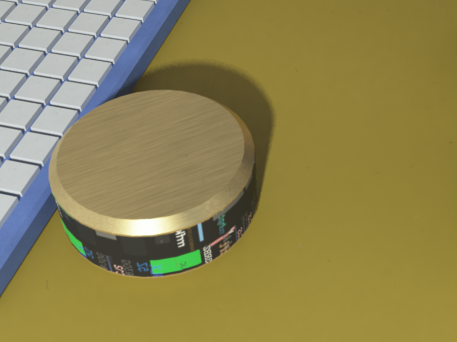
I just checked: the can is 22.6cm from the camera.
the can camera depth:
22.6cm
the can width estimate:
6.1cm
